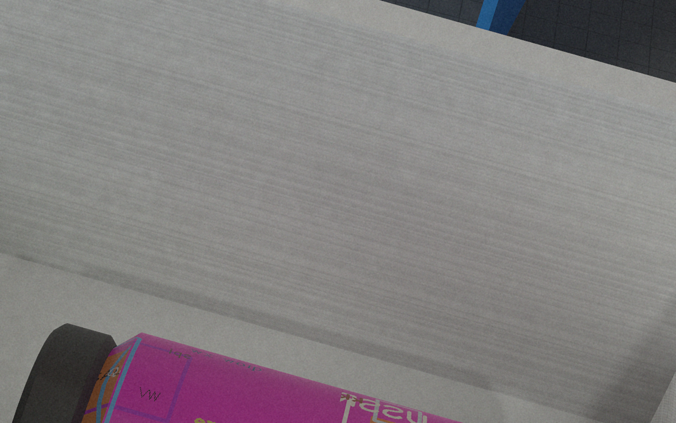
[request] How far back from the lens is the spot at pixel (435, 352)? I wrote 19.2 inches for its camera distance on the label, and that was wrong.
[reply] about 21 inches
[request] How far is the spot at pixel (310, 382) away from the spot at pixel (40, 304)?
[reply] about 4.4 inches
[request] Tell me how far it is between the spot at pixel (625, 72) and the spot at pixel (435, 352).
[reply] about 4.3 inches
